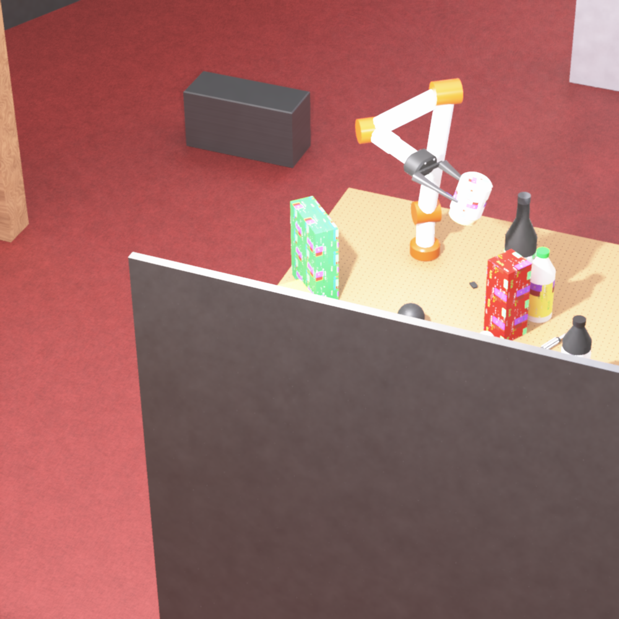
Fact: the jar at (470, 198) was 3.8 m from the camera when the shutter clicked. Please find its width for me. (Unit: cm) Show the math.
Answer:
Distance ≈ 380.0 cm (as stated)
Opposite edges: (454, 193), (485, 204)
Size in pixels = √((485 − 454)² + (204 − 193)²) = 33 px
Focal length ≈ 1750 px
Real size = distance × size in pixels ÷ focal length = 380.0 × 33 ÷ 1750 = 7.2 cm
